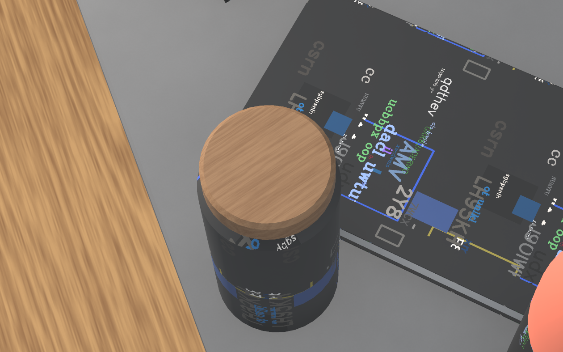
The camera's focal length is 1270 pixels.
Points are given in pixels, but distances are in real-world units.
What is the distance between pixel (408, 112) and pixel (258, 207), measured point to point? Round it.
About 18 centimetres apart.
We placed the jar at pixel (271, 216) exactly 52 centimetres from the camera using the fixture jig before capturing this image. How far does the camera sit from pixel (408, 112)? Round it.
68 centimetres.
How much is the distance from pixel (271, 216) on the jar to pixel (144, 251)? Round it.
119 centimetres
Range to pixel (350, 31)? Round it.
It's 70 centimetres away.
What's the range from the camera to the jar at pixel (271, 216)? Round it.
No need to estimate: it's 52 centimetres.
